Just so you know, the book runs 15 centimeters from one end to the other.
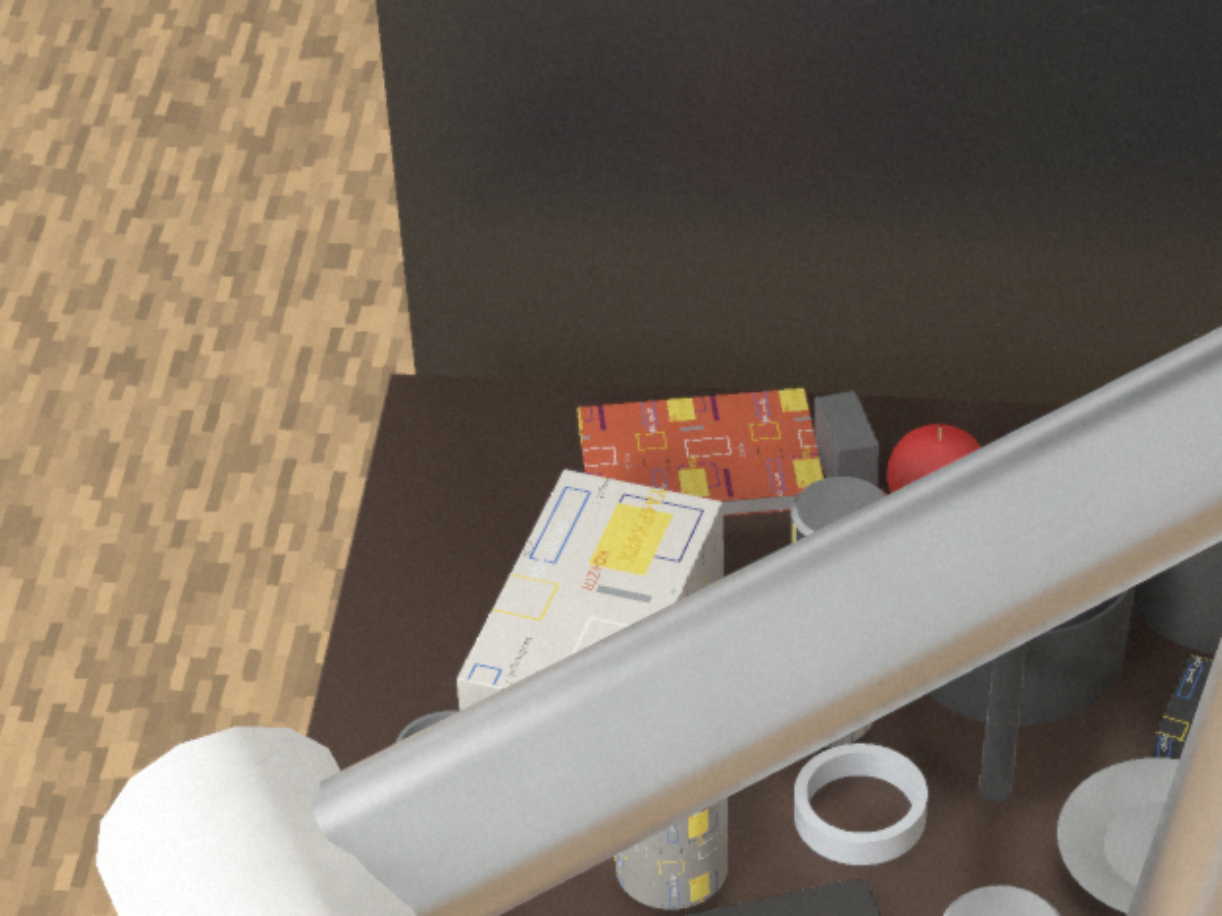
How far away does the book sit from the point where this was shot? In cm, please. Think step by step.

True size = 15.0 cm, as given
Opposite edges: (584, 467), (817, 447)
Size in the image = √((817 - 584)² + (467 - 447)²) = 234 px
Focal length ≈ 3160 px
Distance = focal length × true size / size in the image = 3160 × 15.0 / 234 = 202.6 cm
